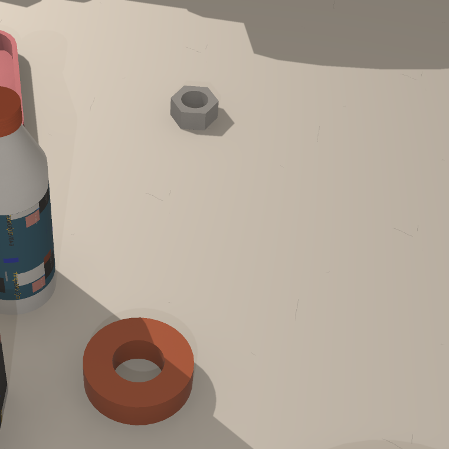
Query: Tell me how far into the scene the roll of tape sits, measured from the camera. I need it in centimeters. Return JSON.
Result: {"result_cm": 64}
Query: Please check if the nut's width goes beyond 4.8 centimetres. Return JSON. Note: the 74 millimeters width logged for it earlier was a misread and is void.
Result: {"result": false}
